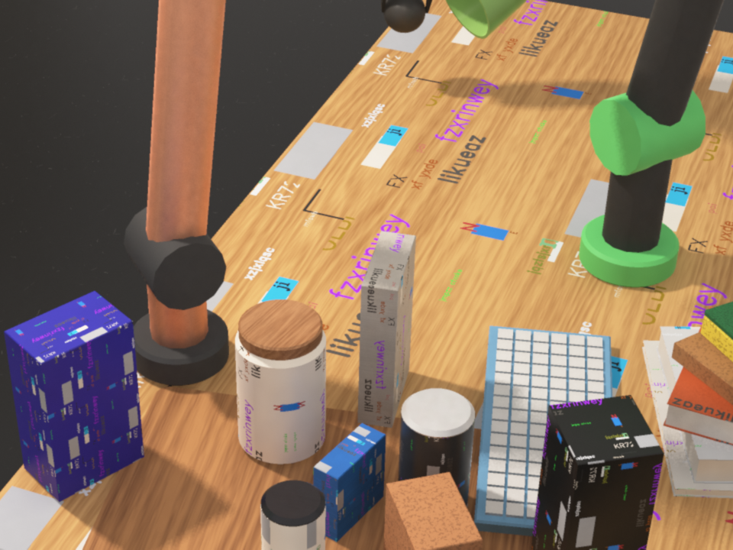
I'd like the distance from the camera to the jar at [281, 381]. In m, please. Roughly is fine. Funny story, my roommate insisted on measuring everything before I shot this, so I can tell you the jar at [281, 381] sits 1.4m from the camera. 1.4m
